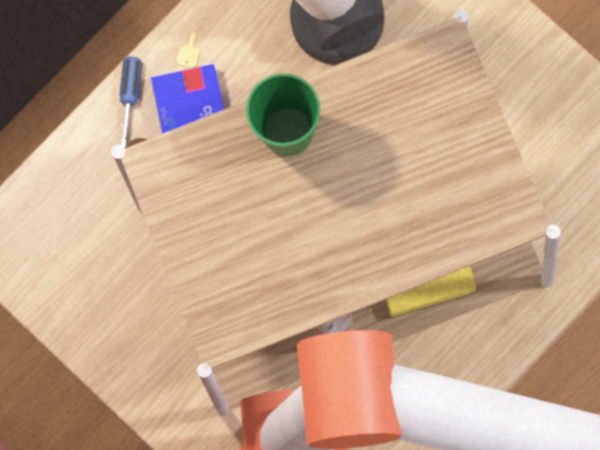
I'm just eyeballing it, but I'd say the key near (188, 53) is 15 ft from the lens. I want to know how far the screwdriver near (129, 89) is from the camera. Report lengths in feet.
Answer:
13.2 ft
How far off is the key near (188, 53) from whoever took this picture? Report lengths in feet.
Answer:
13.3 ft
